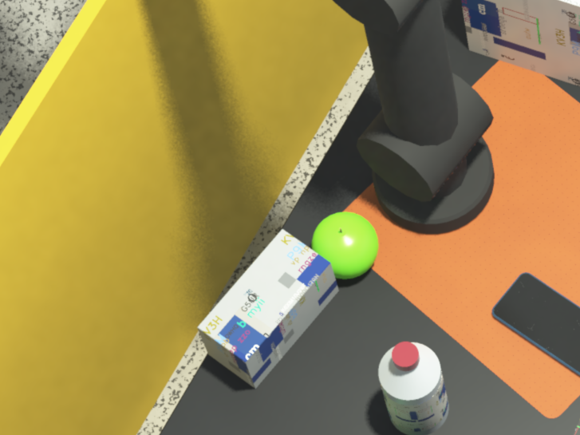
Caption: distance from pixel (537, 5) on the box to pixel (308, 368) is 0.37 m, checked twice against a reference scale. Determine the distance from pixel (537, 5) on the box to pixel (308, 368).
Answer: 0.37 m
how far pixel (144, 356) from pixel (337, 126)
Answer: 0.37 m
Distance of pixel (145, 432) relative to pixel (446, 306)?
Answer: 0.58 m
